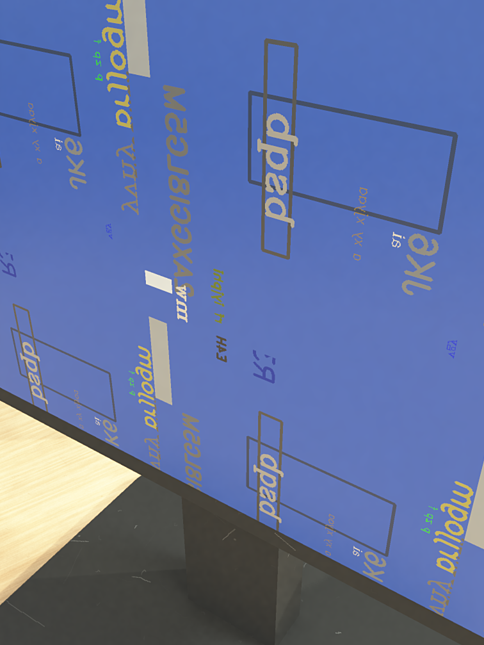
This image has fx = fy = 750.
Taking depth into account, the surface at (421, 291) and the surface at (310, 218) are 4 centimeters apart.
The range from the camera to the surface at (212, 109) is 23.1 centimeters.
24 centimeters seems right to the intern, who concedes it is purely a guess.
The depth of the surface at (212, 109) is 23.1 centimeters.
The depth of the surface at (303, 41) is 20.3 centimeters.
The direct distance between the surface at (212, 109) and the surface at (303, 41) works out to 3.9 centimeters.
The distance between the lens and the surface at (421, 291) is 21.9 centimeters.
